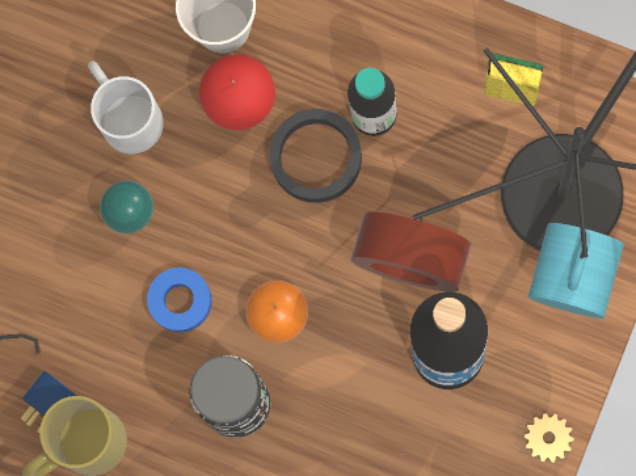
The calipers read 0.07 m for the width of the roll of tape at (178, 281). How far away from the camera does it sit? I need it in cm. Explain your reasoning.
True size ≈ 7.0 cm (from the question)
Endpoints: (156, 277), (201, 321)
Size in pixels = sqrt((201 - 156)^2 + (321 - 277)^2) = 63 px
Focal length ≈ 2220 px
Distance from the camera = focal length * true size / size in pixels = 2220 * 7.0 / 63 = 246.7 cm
